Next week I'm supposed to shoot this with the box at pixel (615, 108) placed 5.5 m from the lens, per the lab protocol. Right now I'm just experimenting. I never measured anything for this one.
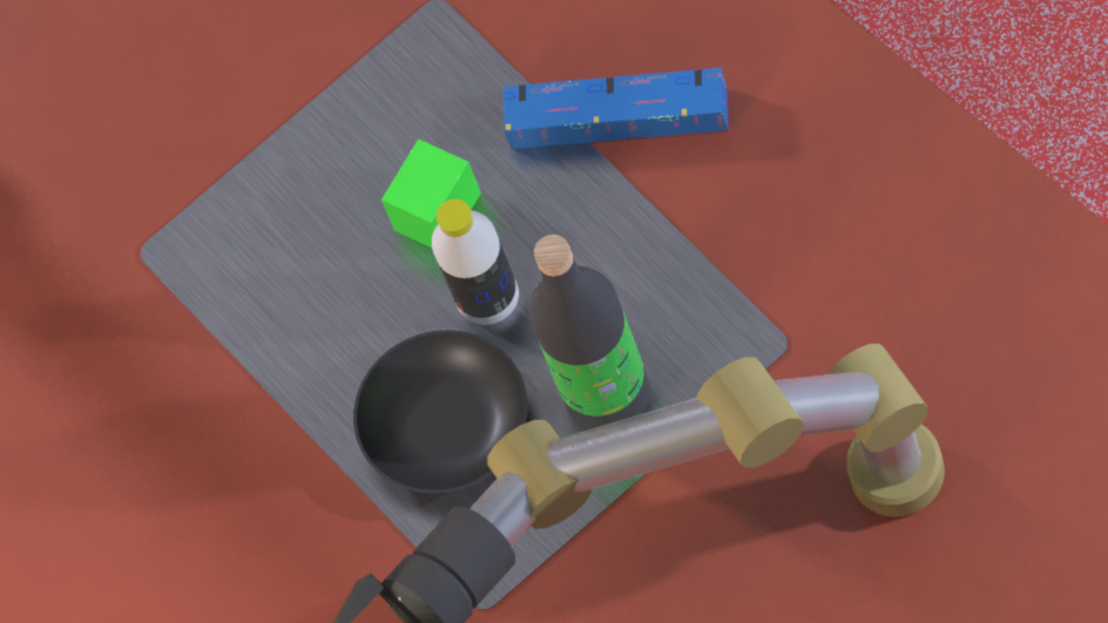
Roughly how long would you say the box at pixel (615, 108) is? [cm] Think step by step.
Depth ≈ 568.3 cm
Edge pixels: (504, 118), (727, 98)
Span in the image = √((727 - 504)² + (118 - 98)²) = 224 px
Focal length ≈ 6480 px
Physical span = depth × span in the image / focal length = 568.3 × 224 / 6480 = 19.6 cm
